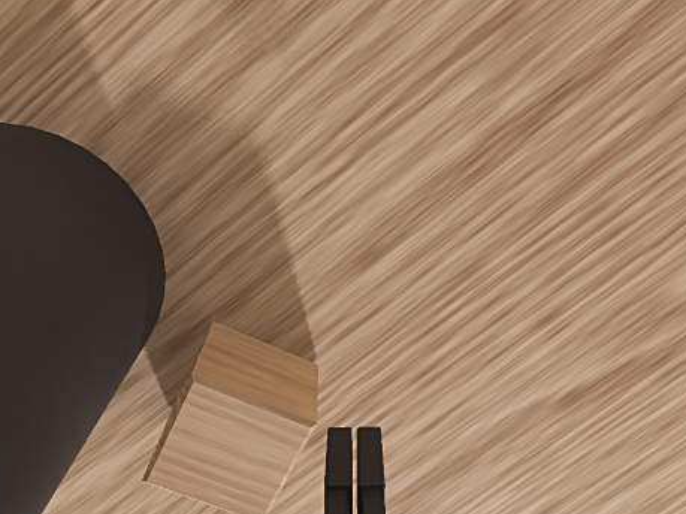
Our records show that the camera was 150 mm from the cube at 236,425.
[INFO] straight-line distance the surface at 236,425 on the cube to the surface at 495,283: 78 mm
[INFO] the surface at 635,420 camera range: 190 mm
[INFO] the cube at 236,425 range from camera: 150 mm
